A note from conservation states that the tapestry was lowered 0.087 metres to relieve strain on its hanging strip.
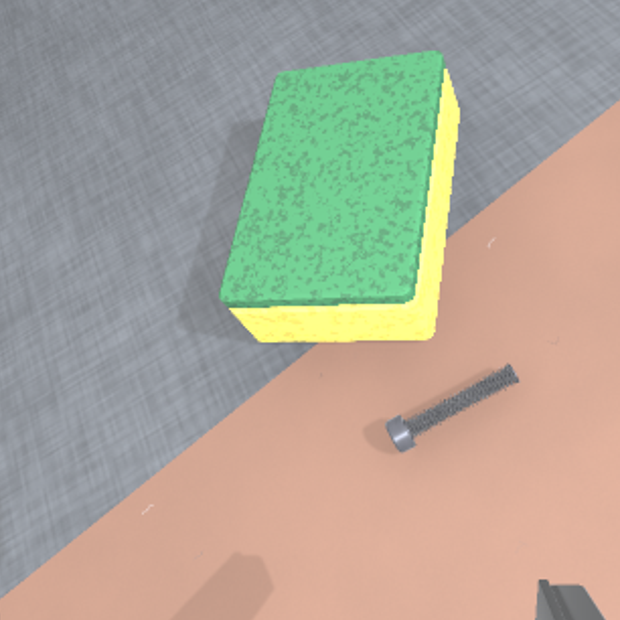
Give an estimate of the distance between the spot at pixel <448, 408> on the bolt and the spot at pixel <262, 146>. approx 0.1 metres
